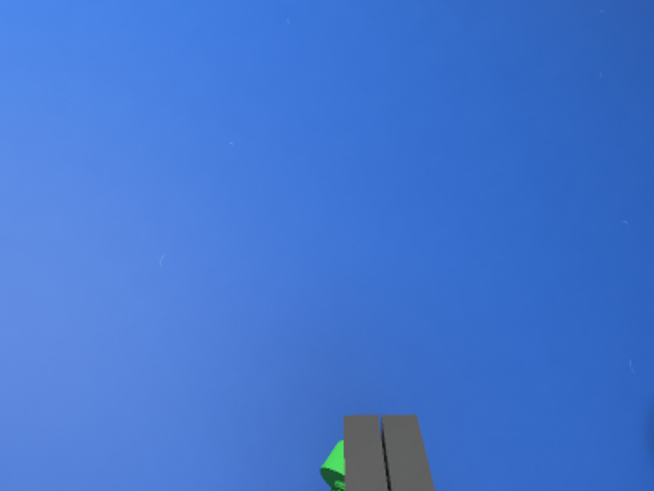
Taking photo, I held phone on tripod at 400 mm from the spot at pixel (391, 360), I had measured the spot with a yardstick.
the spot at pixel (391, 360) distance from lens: 400 mm.
